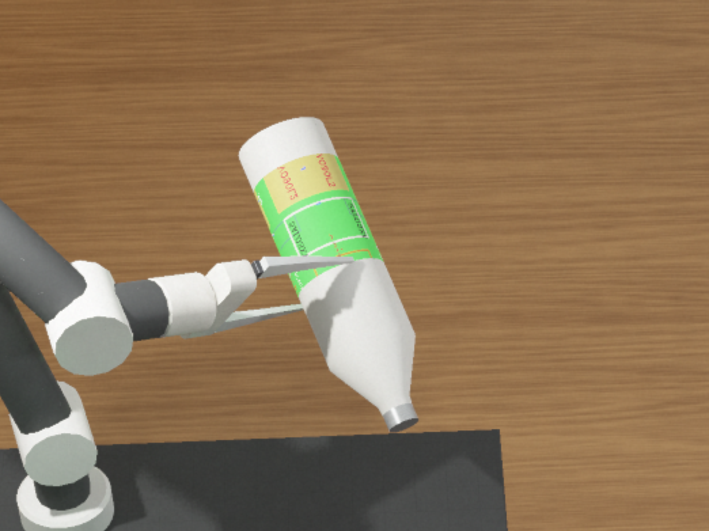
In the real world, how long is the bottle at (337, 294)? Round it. 0.3 m
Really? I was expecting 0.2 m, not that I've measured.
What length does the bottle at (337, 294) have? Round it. 0.3 m
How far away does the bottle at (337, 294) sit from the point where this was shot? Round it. 2.4 m
